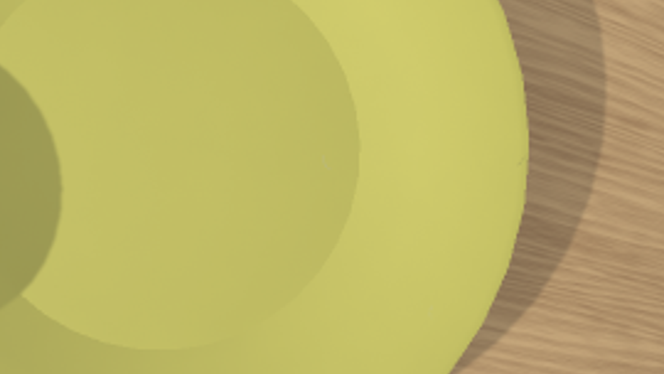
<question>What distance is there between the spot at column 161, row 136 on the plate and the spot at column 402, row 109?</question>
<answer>68mm</answer>
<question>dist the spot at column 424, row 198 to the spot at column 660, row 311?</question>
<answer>103mm</answer>
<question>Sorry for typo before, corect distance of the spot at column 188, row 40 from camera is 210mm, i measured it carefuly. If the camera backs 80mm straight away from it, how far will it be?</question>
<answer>290mm</answer>
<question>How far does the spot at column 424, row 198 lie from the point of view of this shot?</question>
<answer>220mm</answer>
